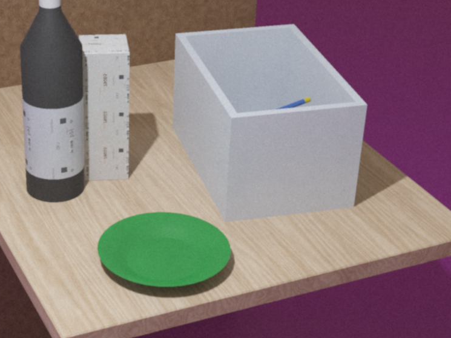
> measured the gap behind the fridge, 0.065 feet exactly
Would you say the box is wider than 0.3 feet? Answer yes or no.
No
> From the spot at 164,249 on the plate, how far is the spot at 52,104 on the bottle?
That's roughly 0.8 feet.
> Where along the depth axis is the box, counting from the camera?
That's 5.4 feet.
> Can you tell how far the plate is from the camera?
Roughly 5 feet.
